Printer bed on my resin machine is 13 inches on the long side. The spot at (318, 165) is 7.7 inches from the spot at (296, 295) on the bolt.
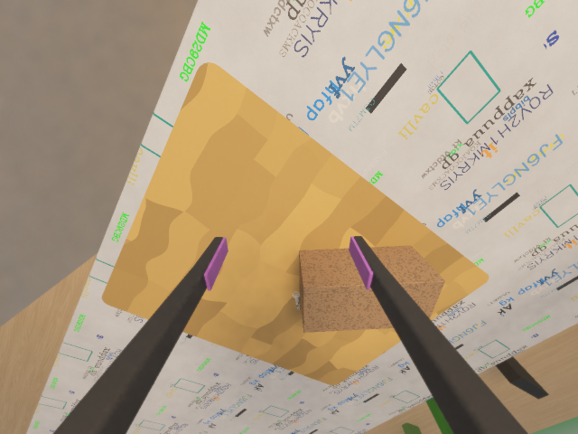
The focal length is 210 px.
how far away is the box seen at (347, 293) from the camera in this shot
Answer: around 9.1 inches
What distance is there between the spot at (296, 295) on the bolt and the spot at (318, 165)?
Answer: 7.7 inches
